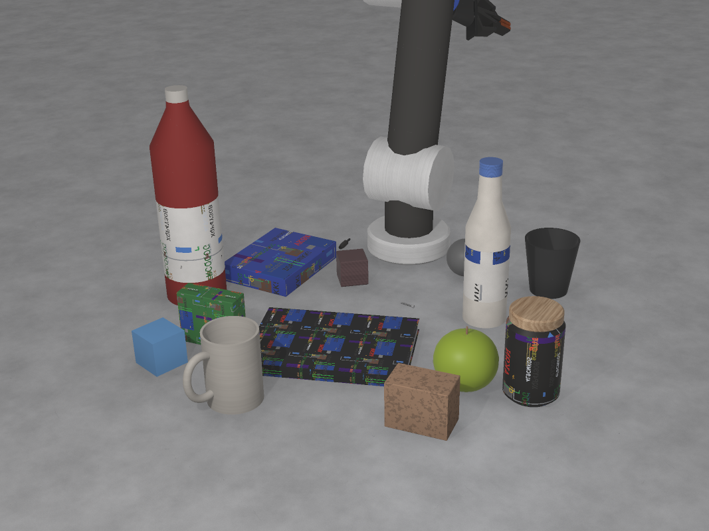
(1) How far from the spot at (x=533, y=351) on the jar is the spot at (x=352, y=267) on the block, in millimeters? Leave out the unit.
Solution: 388
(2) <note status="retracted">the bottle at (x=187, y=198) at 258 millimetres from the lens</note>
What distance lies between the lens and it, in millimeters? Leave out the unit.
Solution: 1336
